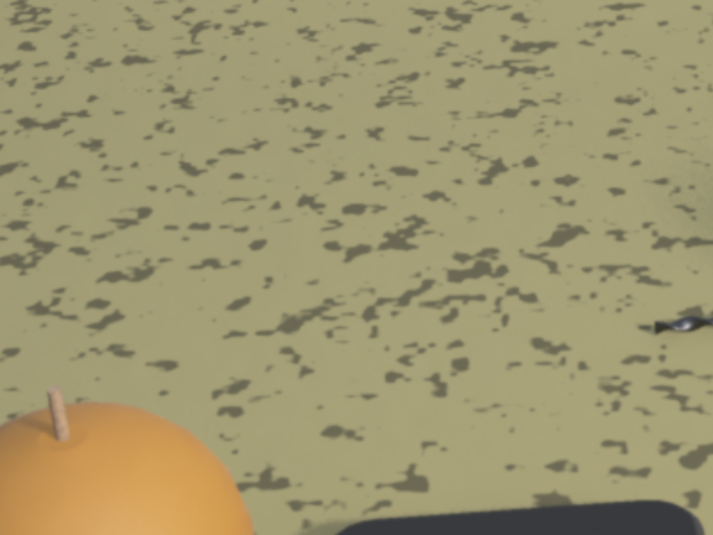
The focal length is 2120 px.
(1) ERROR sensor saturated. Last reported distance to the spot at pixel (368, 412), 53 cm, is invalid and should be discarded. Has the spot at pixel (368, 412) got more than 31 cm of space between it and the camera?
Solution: yep
